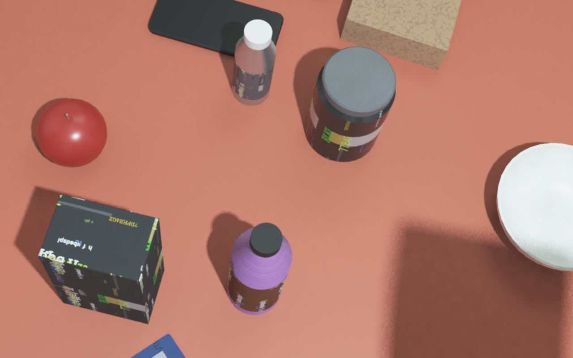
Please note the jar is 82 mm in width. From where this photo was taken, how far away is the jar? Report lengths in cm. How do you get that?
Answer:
Actual size ~ 8.2 cm (given)
Edges: (314, 89), (385, 119)
Size in the image = sqrt((385 - 314)**2 + (119 - 89)**2) = 77 px
Focal length ~ 880 px
Distance from the camera = focal length * actual size / size in the image = 880 * 8.2 / 77 = 93.7 cm
